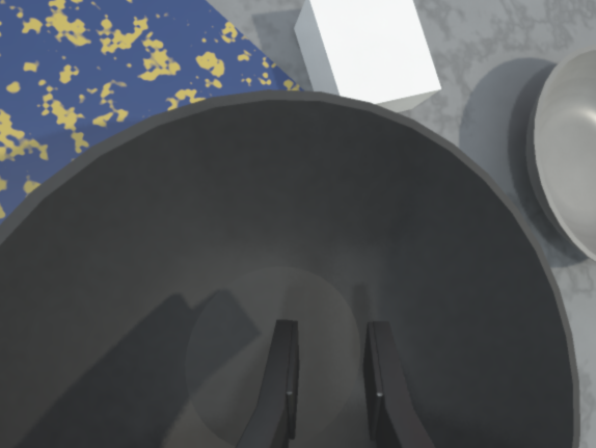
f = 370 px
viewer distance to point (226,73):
170 mm
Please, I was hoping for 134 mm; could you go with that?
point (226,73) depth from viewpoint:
170 mm
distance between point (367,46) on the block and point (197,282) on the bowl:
126 mm
